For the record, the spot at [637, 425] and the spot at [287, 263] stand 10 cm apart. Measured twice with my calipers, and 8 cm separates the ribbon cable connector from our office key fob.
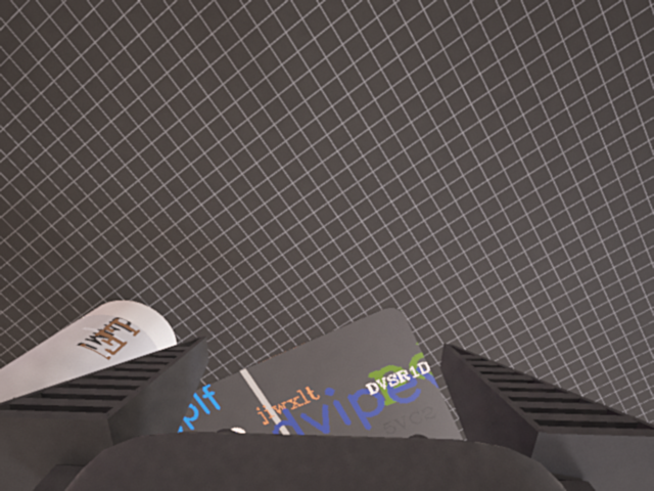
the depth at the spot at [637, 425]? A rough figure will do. 5 cm.
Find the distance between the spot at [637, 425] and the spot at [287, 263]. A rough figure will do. 10 cm.
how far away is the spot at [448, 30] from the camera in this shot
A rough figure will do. 10 cm.
